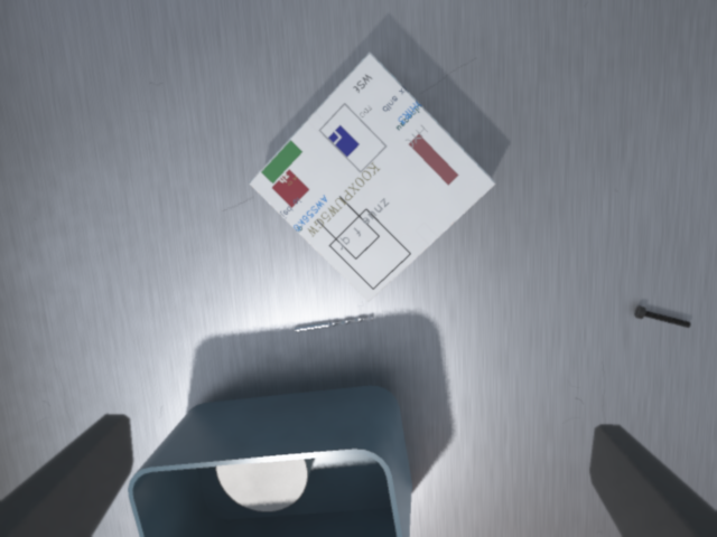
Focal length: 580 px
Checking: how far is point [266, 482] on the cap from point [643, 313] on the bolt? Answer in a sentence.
The direct distance between point [266, 482] on the cap and point [643, 313] on the bolt works out to 25 cm.

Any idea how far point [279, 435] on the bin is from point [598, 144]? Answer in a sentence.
From point [279, 435] on the bin to point [598, 144] it is 24 cm.

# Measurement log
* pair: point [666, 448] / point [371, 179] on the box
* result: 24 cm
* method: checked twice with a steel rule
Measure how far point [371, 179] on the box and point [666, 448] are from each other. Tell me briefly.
Straight-line distance, point [371, 179] on the box to point [666, 448]: 24 cm.

